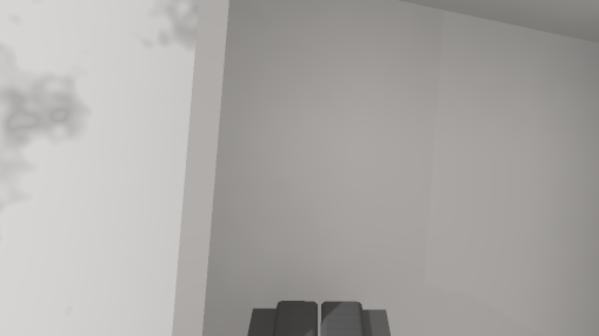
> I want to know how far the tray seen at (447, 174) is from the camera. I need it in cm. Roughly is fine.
The camera is separated from the tray seen at (447, 174) by 12 centimeters.
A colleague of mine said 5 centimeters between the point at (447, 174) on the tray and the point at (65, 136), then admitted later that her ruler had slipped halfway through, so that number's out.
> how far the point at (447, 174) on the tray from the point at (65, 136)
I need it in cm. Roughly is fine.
In the real scene, the point at (447, 174) on the tray and the point at (65, 136) are separated by 10 centimeters, point to point.
